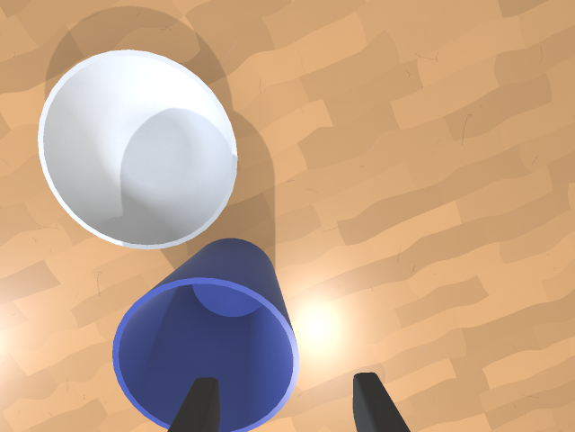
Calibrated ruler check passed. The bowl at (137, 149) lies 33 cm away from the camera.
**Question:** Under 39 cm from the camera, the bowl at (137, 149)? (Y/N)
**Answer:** Y

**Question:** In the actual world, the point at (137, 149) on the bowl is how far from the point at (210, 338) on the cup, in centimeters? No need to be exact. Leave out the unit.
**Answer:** 18

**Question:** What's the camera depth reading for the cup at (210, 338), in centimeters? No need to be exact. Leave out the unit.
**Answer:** 34

